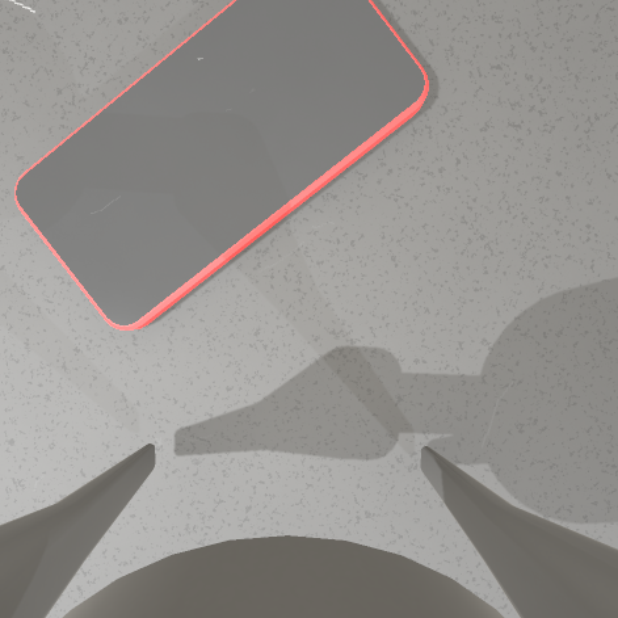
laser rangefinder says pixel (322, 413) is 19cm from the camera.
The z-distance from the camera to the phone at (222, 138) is 18cm.
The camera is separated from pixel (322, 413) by 19cm.
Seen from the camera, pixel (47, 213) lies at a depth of 18cm.
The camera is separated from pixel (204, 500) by 19cm.
